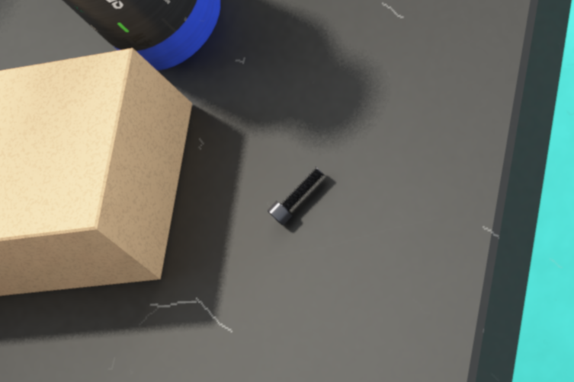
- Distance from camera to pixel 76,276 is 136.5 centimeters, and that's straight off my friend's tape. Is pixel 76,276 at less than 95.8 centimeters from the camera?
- no
